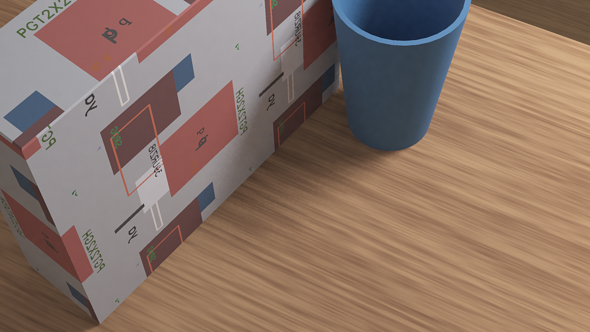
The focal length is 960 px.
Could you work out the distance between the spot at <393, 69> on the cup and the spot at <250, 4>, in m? Approx. 0.083 m
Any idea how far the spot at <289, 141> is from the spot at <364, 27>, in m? Approx. 0.079 m
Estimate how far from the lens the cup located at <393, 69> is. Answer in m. Approx. 0.481 m
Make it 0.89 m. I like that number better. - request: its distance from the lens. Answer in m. Approx. 0.481 m
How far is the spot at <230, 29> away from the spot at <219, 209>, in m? Approx. 0.128 m
